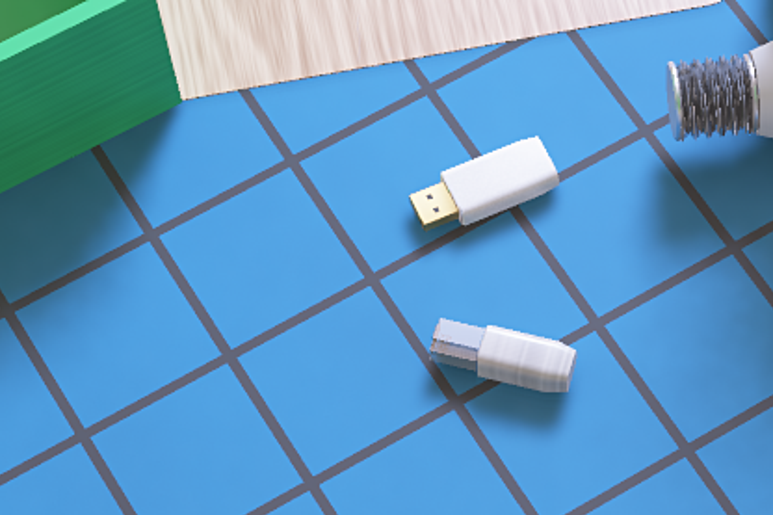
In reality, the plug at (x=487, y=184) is 1.8 cm wide.
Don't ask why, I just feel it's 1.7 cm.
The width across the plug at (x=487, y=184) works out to 1.8 cm.
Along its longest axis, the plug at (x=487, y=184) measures 4.5 cm.
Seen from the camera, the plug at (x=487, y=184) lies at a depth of 80.7 cm.
